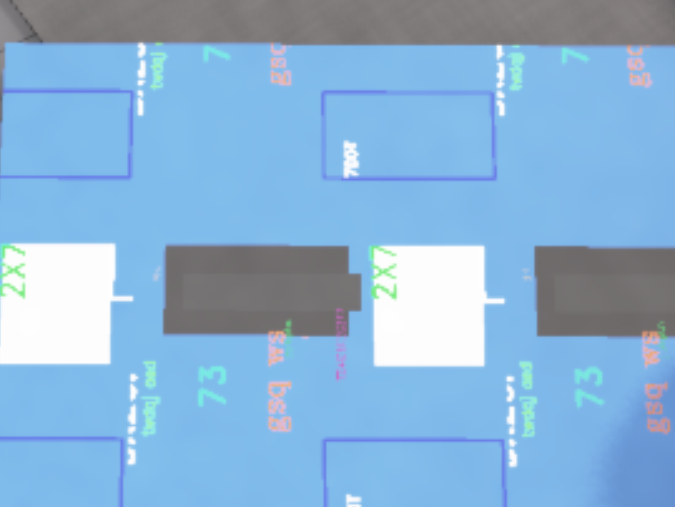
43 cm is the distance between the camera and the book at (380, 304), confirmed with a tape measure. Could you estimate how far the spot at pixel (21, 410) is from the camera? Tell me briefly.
Along the camera's viewing axis, the spot at pixel (21, 410) is 42.1 cm out.
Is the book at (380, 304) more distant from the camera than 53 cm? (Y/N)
N
